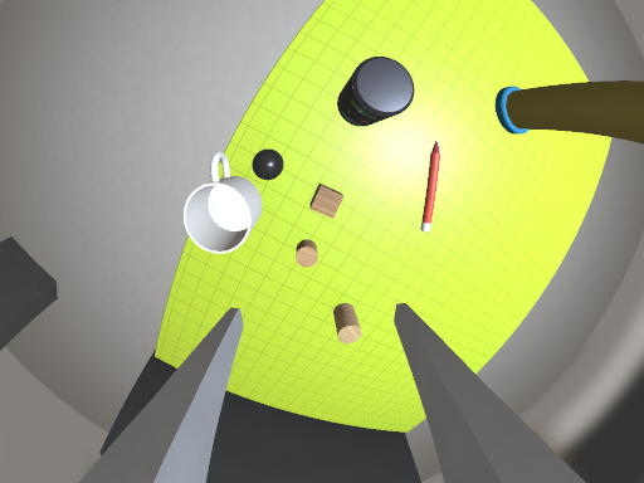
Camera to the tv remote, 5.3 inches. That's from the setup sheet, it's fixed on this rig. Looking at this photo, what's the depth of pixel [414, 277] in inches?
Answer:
Relative to the camera, pixel [414, 277] sits at a depth of 16.9 inches.
